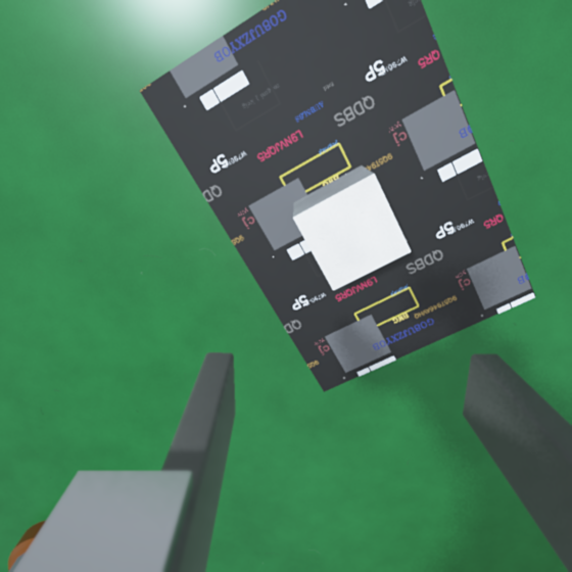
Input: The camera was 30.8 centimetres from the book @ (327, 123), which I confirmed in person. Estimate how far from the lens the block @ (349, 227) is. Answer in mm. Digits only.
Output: 277
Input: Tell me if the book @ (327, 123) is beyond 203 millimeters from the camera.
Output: yep
